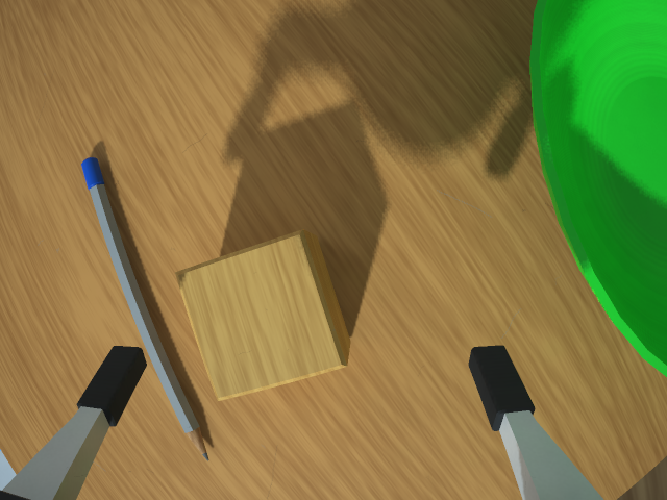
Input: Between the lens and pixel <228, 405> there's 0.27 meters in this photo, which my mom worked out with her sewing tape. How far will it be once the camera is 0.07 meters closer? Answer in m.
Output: 0.2 meters
